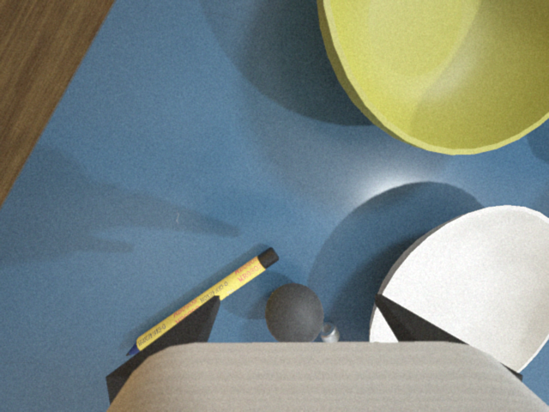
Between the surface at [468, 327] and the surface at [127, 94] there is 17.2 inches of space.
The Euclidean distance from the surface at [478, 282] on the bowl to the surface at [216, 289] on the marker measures 12 inches.
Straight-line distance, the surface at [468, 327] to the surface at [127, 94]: 17.2 inches.
